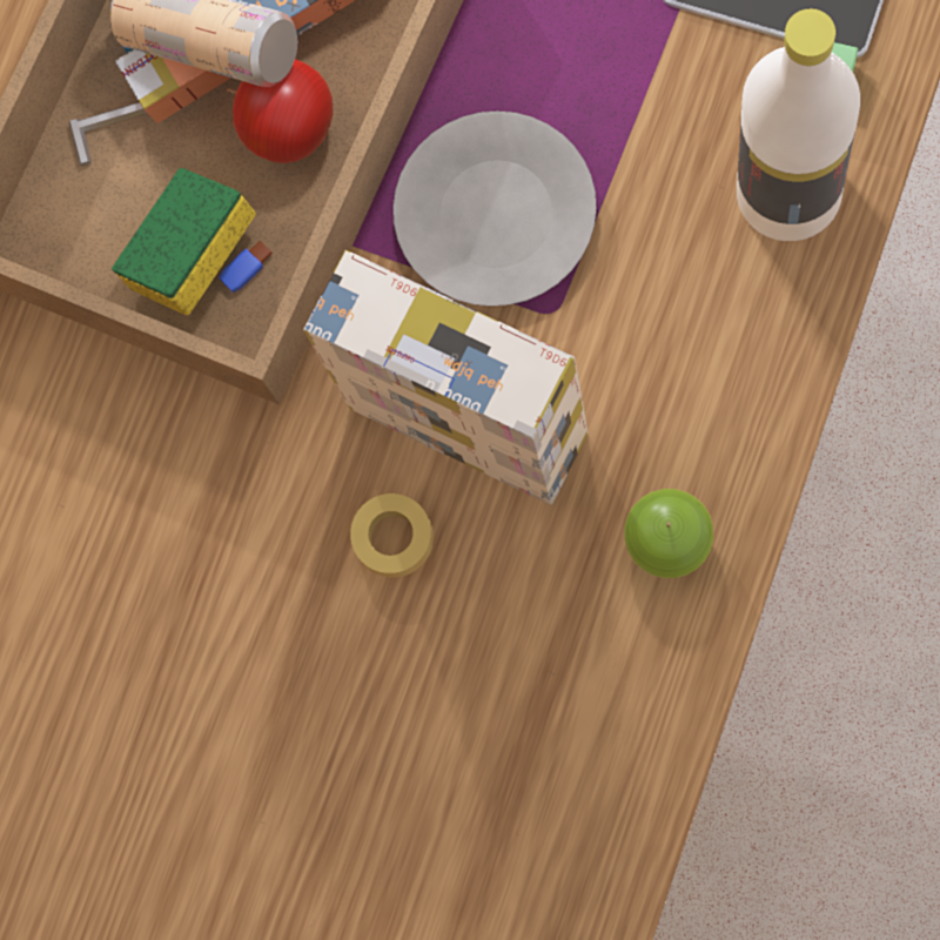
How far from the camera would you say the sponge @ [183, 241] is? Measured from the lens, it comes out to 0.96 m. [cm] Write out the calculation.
Distance from the camera = 96.0 cm (from the question)
So the depth is 96.0 cm.
